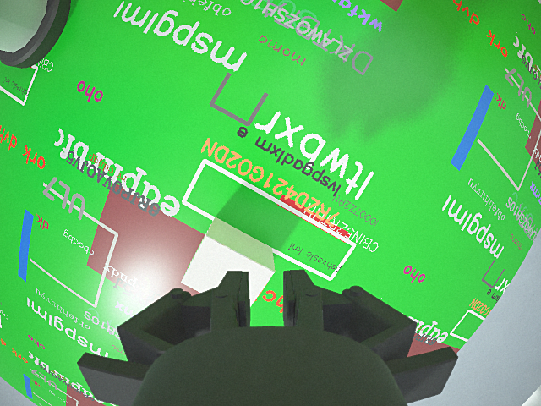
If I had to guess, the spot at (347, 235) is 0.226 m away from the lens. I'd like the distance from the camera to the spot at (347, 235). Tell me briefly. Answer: Somewhere near 0.21 m.
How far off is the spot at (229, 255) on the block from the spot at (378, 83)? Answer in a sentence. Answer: It's about 0.163 m.
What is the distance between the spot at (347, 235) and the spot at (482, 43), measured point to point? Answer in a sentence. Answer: My estimate is 0.226 m.
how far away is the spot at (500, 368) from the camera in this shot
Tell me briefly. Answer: 1.463 m.
